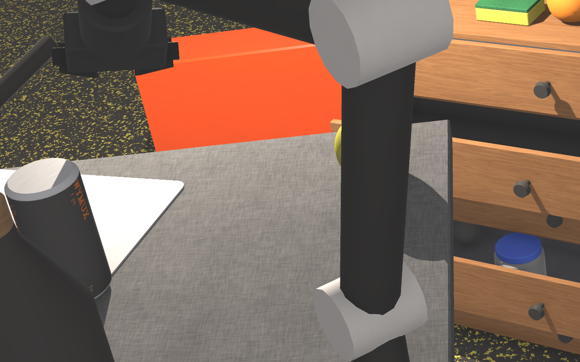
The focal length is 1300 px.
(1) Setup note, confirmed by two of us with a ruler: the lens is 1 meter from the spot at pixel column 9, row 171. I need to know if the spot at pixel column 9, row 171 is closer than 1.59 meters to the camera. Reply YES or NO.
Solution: YES
